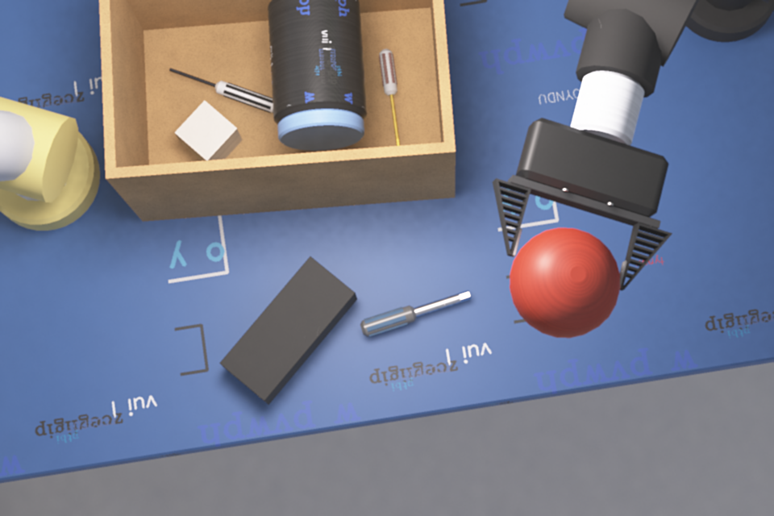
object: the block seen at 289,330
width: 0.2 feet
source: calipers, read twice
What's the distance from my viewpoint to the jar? Around 4.9 feet
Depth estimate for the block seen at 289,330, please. Around 5.1 feet
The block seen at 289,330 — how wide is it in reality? 0.2 feet
